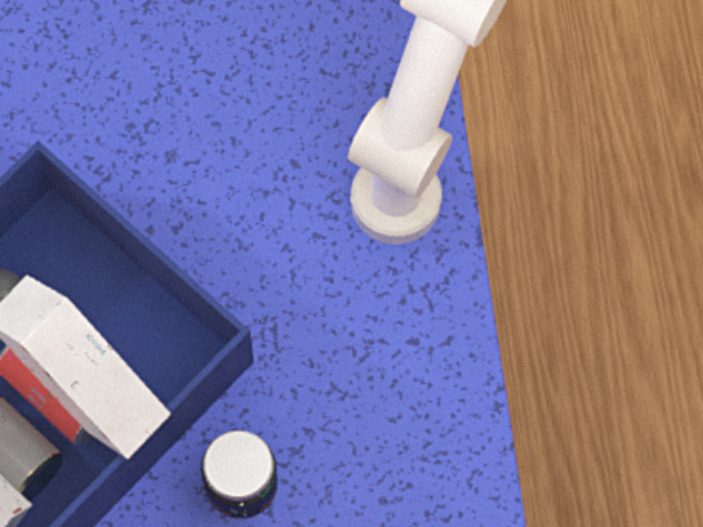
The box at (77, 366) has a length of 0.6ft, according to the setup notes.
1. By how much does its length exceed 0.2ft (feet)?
0.4
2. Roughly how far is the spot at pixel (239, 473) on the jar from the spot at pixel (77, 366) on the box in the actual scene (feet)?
0.6
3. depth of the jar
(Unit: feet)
6.9
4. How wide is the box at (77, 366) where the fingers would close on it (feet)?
0.2
